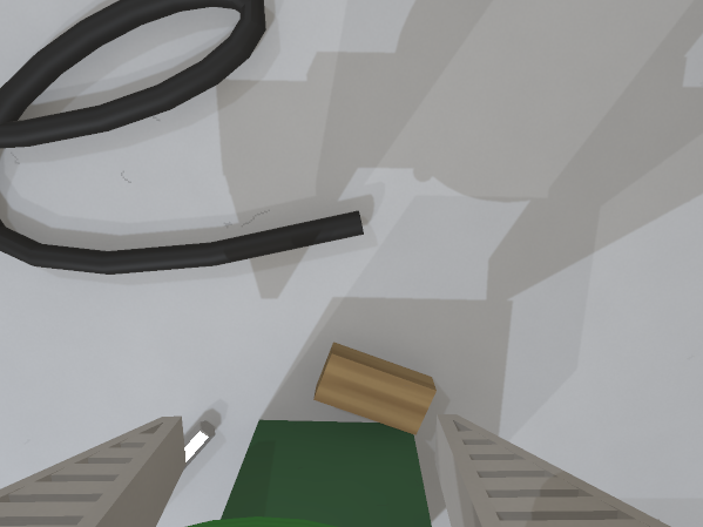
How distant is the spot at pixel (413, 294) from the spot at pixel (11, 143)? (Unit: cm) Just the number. 12
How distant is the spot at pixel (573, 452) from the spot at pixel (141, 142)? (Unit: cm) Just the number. 16.5
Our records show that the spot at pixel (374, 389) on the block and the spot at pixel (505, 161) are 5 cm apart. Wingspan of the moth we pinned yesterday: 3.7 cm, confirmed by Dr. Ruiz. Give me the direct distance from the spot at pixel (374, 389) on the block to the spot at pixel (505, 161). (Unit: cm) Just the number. 5
